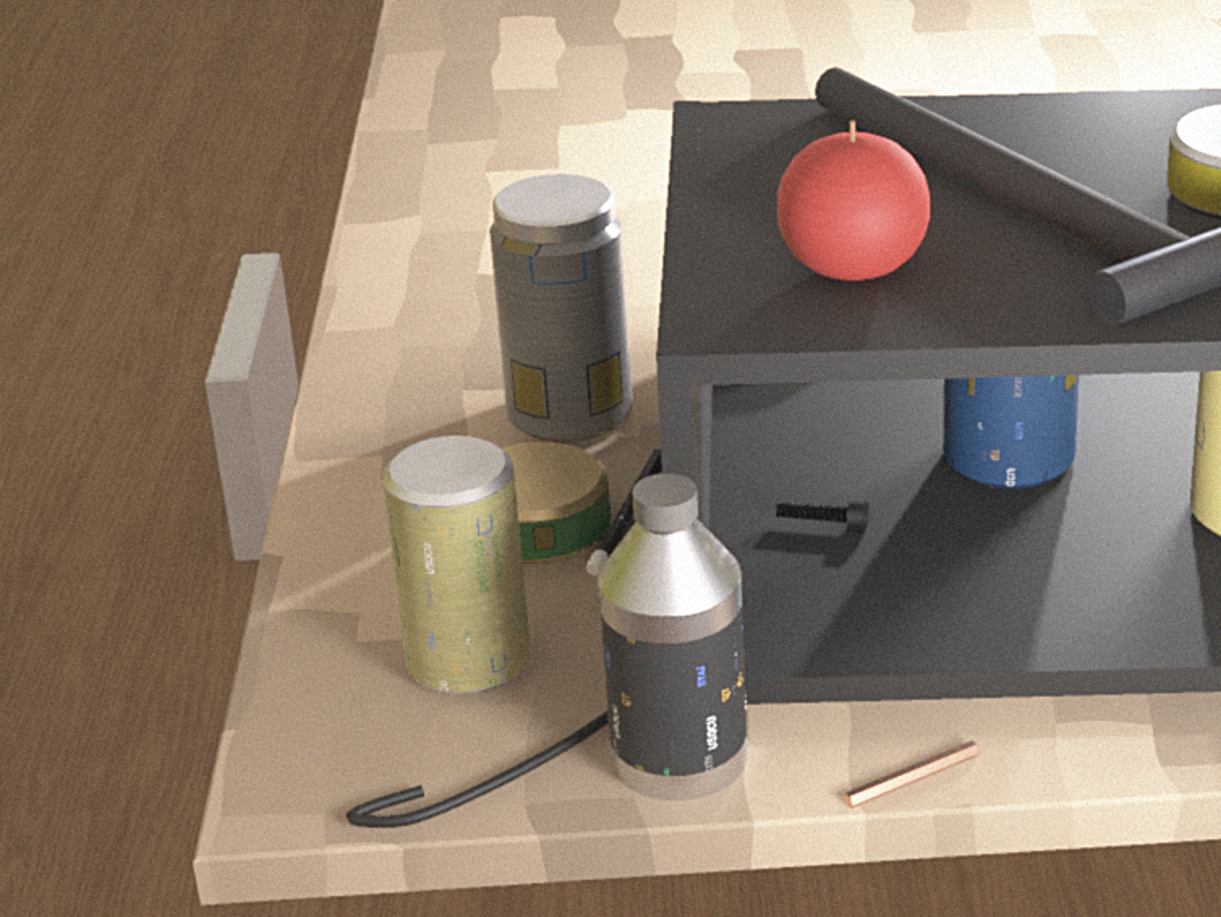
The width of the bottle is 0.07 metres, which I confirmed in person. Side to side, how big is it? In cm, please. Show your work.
Physical size = 7.0 cm (your figure)
There's nothing to calculate: the width is 7.0 cm.
